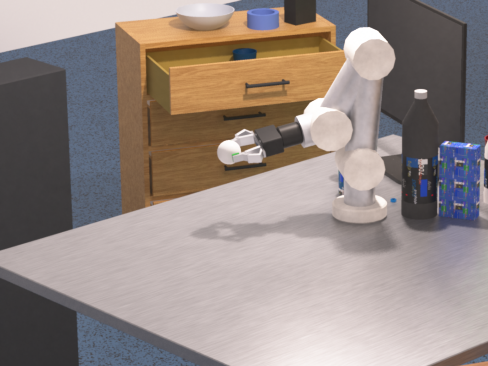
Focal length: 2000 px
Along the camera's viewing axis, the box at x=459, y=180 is 4.81 m out.
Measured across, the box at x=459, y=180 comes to 0.1 m.
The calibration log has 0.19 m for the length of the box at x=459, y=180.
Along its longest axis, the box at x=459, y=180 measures 0.19 m.
